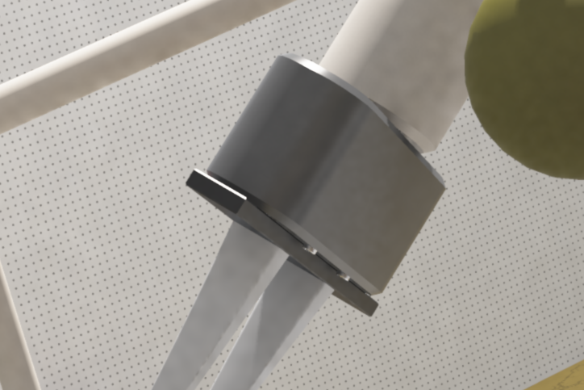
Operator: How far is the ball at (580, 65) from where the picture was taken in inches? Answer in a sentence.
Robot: Relative to the camera, the ball at (580, 65) sits at a depth of 20.9 inches.
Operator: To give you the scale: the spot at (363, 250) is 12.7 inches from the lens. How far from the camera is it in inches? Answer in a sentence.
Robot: The spot at (363, 250) has a depth from the camera of 12.7 inches.
